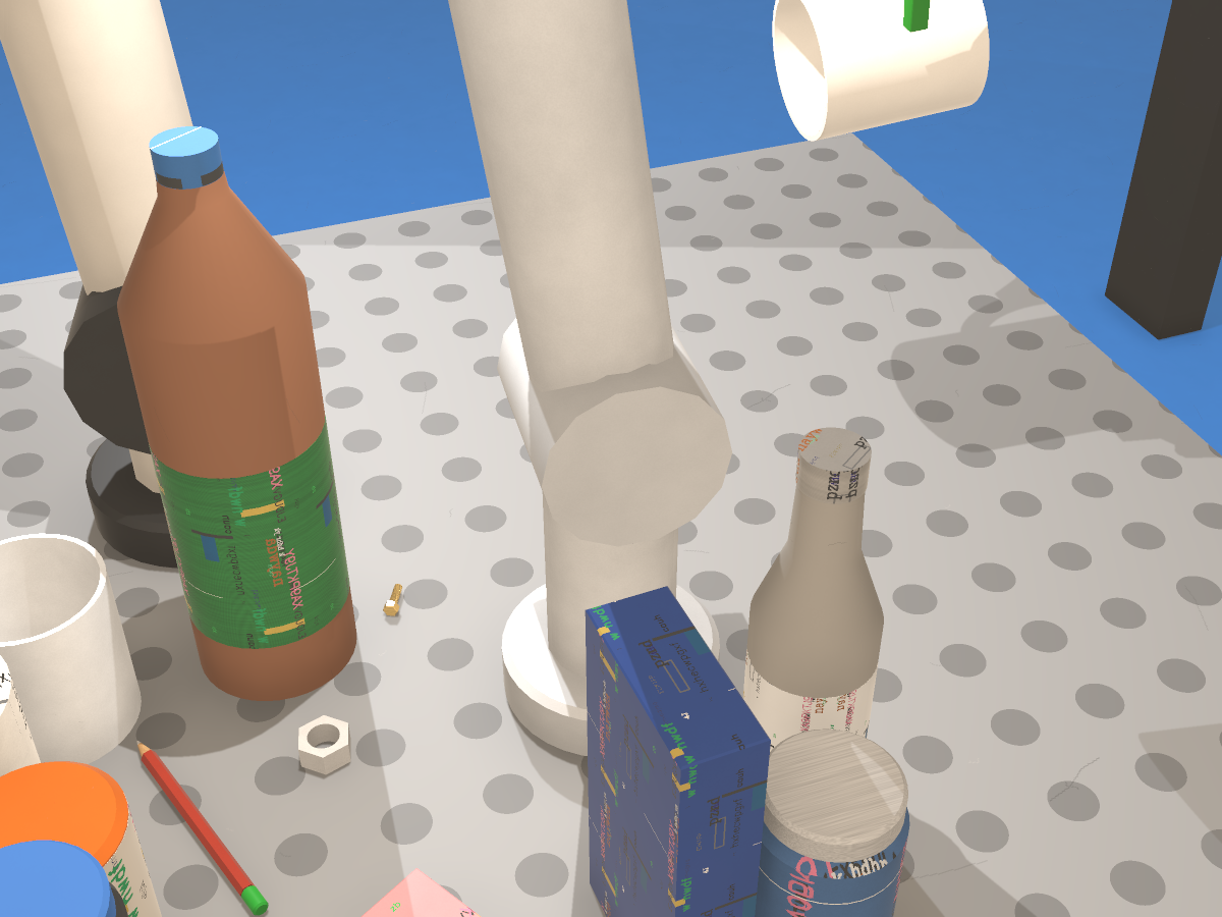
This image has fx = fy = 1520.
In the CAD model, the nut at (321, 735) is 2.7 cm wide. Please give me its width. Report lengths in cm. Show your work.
Physical size ≈ 2.7 cm (your figure)
So the width is 2.7 cm.
